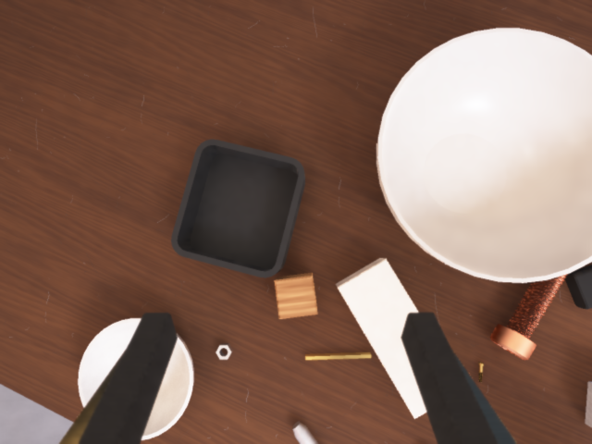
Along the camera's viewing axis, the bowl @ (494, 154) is 30.4 cm out.
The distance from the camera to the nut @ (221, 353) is 30.3 cm.
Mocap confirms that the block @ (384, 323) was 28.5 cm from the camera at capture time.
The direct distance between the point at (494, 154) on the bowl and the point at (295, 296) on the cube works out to 24.2 cm.
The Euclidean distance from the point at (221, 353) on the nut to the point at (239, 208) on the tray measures 14.6 cm.
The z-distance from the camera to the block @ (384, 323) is 28.5 cm.
